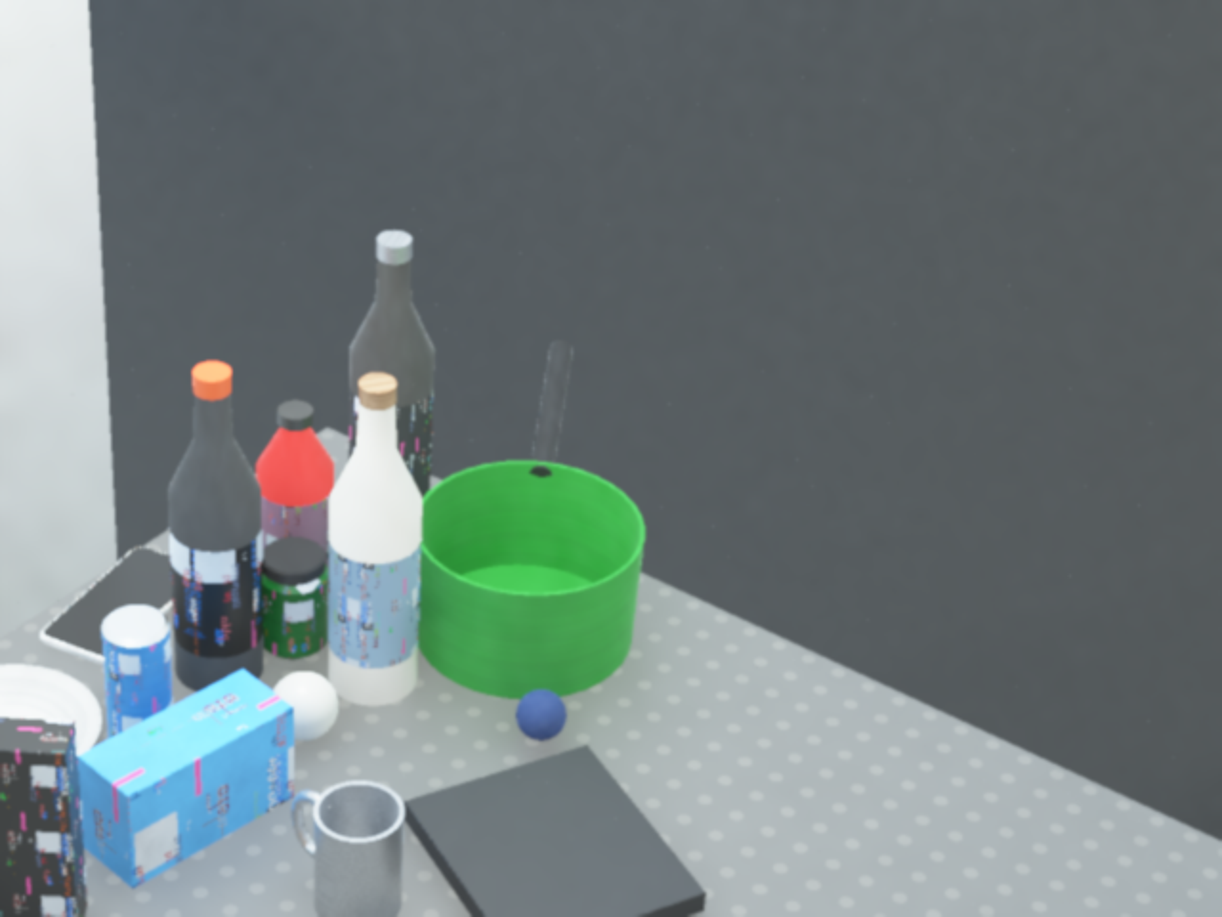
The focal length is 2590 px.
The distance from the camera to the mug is 1.93 m.
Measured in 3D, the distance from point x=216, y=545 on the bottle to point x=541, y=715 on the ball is 0.3 m.
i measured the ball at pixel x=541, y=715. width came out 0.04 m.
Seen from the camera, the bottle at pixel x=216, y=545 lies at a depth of 2.05 m.
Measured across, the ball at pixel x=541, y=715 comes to 0.04 m.
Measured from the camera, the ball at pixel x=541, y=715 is 2.09 m away.
